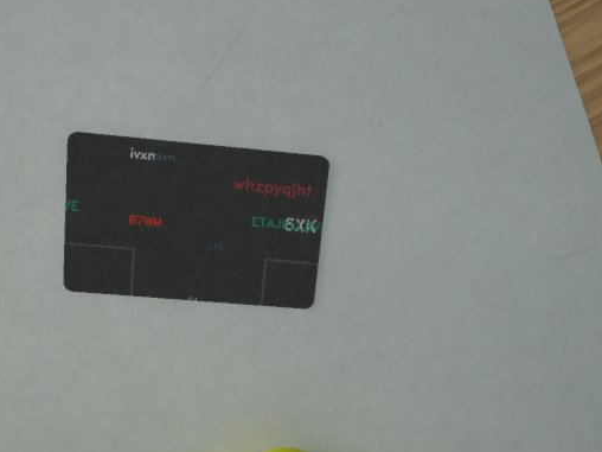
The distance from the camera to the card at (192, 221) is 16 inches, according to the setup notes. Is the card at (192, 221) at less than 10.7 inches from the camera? No.
